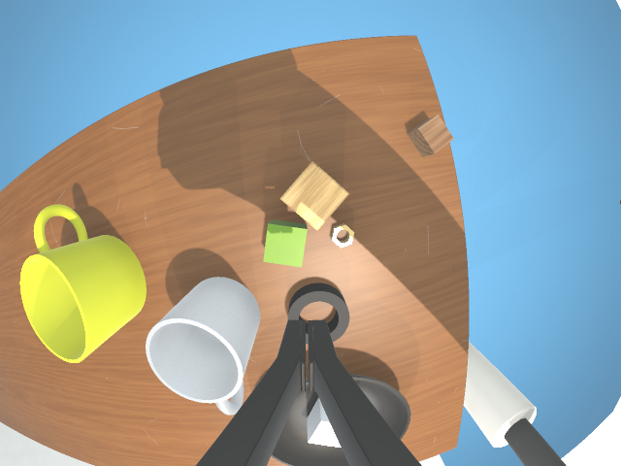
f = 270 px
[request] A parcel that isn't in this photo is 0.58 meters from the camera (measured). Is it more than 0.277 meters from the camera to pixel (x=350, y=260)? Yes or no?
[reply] no
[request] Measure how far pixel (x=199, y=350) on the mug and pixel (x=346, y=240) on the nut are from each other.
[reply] 0.155 meters
